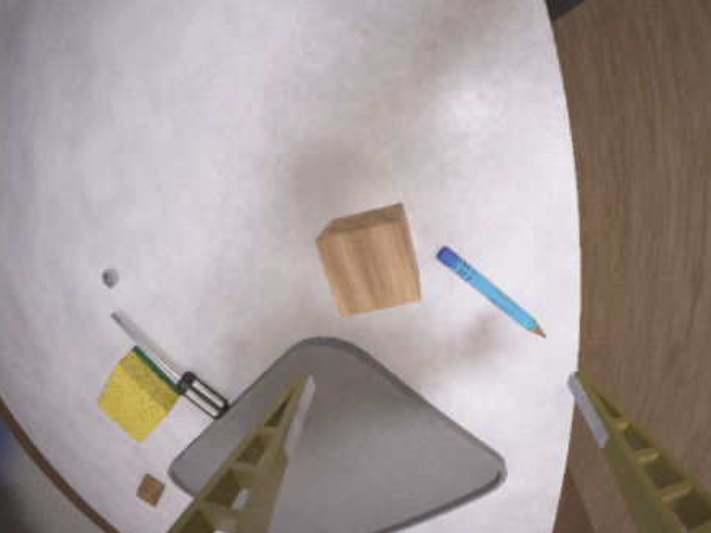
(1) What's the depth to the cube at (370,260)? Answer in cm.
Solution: About 14.8cm.
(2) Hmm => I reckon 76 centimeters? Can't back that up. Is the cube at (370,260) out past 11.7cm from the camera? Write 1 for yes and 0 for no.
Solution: 1
